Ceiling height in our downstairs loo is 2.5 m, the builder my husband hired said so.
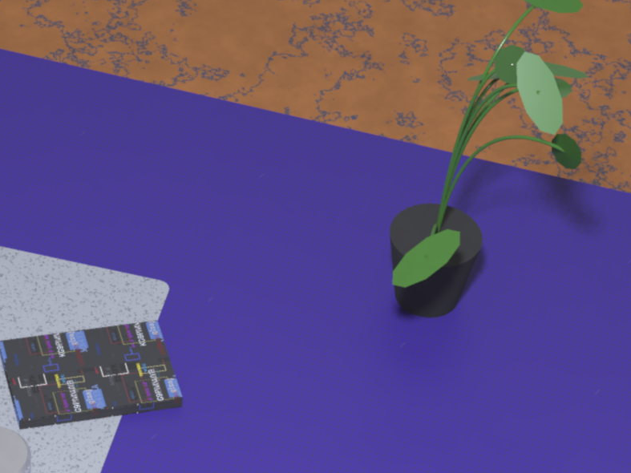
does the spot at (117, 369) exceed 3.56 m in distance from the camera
Nope

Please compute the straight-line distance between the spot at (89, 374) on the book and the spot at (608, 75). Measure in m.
About 2 m

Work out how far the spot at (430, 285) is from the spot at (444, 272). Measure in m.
About 0.03 m

